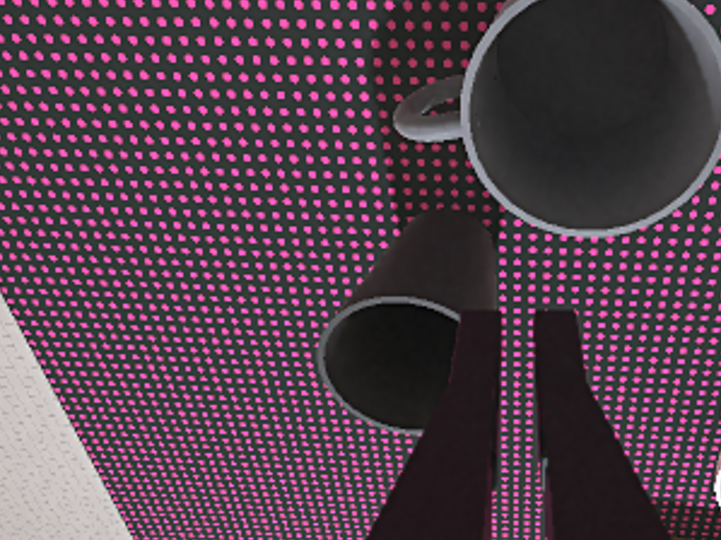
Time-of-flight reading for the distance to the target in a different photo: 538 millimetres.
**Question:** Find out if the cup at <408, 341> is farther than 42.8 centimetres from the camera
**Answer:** no

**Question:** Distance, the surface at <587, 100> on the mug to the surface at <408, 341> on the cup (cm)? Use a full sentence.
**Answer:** The straight-line distance between the surface at <587, 100> on the mug and the surface at <408, 341> on the cup is 16.3 centimetres.

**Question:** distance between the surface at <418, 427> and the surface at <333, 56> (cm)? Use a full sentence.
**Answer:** In the real scene, the surface at <418, 427> and the surface at <333, 56> are separated by 19.4 centimetres, point to point.

